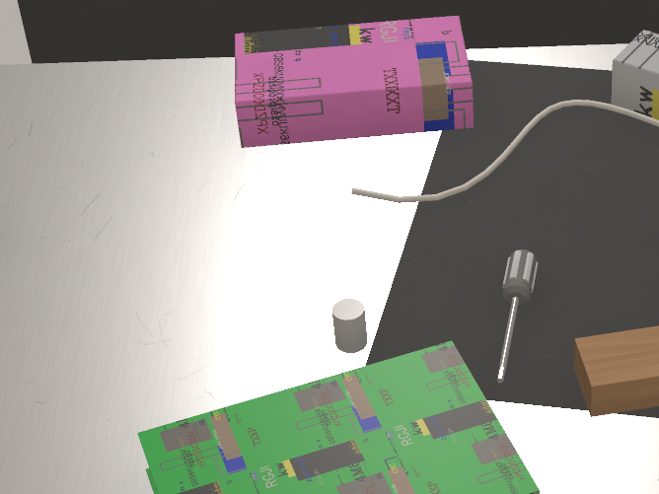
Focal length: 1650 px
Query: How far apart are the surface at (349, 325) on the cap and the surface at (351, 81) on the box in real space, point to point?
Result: 0.24m.
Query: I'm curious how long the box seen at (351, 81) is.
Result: 0.16m.
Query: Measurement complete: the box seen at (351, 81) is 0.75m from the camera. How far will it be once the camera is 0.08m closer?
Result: 0.67m.
